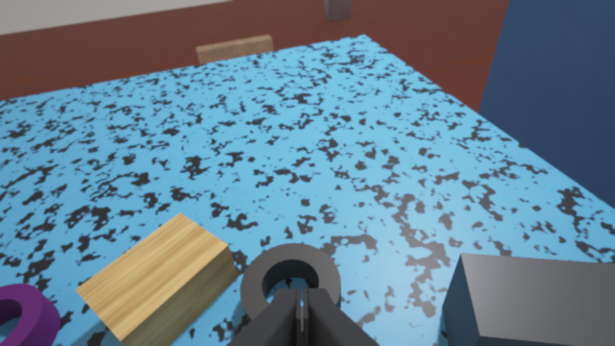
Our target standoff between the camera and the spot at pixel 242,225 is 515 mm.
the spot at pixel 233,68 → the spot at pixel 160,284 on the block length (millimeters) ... 355
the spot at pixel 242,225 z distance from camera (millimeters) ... 255
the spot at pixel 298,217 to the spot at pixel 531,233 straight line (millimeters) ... 158
